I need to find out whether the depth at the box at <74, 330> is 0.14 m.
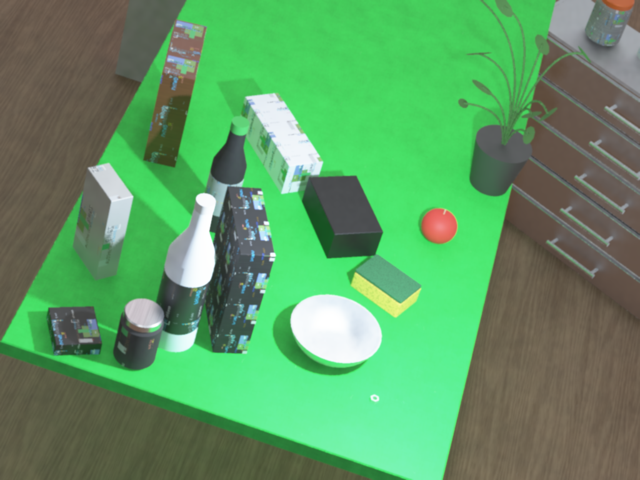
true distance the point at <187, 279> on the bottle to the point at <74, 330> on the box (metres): 0.21
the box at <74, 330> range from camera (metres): 2.79
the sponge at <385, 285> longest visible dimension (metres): 0.11
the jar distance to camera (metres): 2.74
